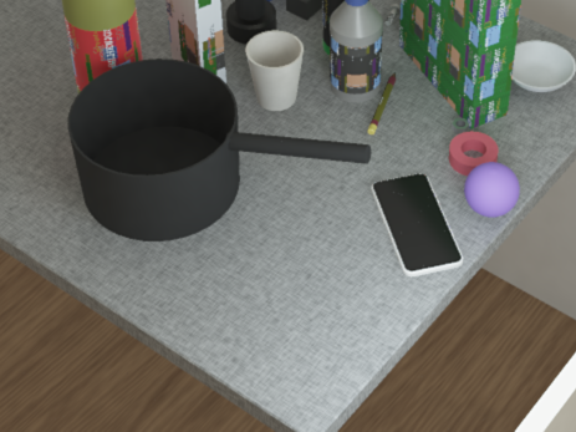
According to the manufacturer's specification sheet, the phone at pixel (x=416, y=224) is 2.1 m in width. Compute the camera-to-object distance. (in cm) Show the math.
2.1 m can't be right, so I'll go by the picture.
Real span ≈ 7.3 cm
Edge pixels: (389, 235), (444, 213)
Span in pixels = √((444 − 389)² + (235 − 213)²) = 59 px
Focal length ≈ 1390 px
Distance = focal length × real span ÷ span in pixels = 1390 × 7.3 ÷ 59 = 172.0 cm
